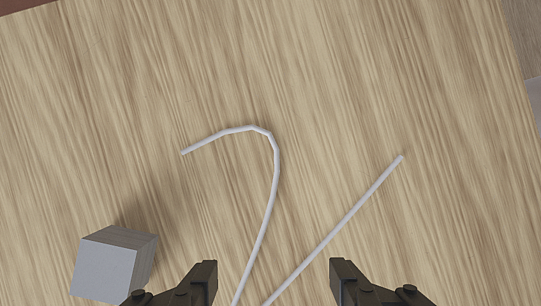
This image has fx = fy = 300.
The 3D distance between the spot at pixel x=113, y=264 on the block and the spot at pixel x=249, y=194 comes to 108 mm.
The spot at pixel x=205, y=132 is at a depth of 247 mm.
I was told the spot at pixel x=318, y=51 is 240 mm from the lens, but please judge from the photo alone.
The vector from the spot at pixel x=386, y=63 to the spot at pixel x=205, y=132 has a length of 159 mm.
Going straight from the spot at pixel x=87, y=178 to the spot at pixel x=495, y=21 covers 357 mm.
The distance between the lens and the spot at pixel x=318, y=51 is 246 mm.
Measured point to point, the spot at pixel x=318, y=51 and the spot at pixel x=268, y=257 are 174 mm apart.
